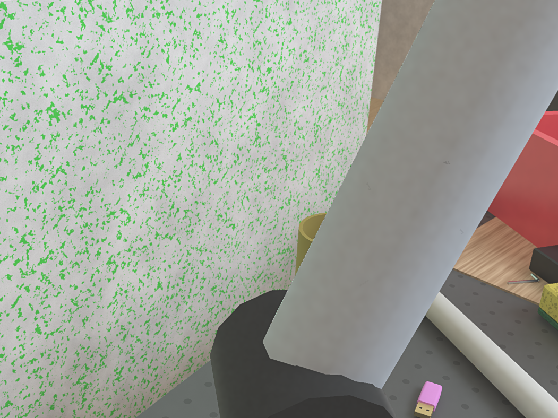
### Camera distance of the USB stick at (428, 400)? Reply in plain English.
Relative to the camera, the USB stick at (428, 400) sits at a depth of 509 mm.

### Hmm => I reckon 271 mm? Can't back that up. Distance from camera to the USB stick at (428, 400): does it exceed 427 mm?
yes

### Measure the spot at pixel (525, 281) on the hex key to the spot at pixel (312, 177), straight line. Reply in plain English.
The Euclidean distance from the spot at pixel (525, 281) on the hex key to the spot at pixel (312, 177) measures 411 mm.

